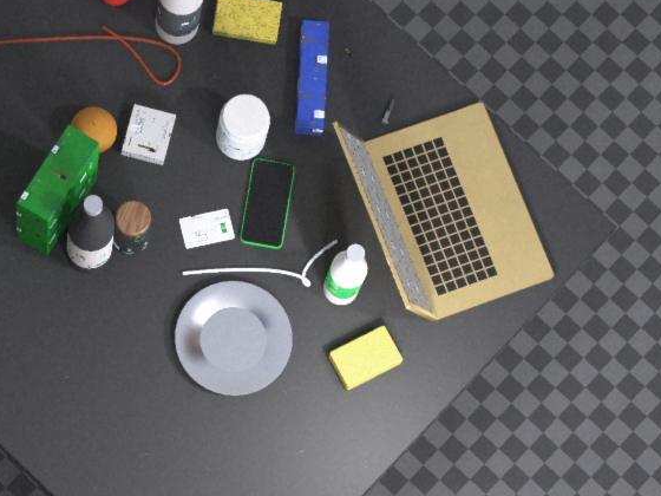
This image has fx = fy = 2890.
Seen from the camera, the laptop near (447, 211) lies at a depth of 16.4 feet.
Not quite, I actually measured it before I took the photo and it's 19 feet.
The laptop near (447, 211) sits 19 feet from the camera.
